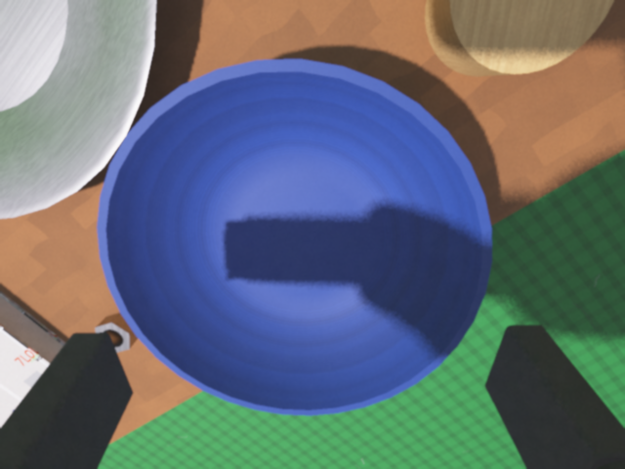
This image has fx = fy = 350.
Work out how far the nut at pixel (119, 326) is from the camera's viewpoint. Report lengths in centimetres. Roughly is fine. about 16 centimetres
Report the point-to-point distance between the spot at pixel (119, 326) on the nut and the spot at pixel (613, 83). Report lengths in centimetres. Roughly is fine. about 22 centimetres
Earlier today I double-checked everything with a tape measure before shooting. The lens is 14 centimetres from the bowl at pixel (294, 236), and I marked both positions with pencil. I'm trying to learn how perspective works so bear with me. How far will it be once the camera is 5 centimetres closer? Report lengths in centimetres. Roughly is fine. 9 centimetres
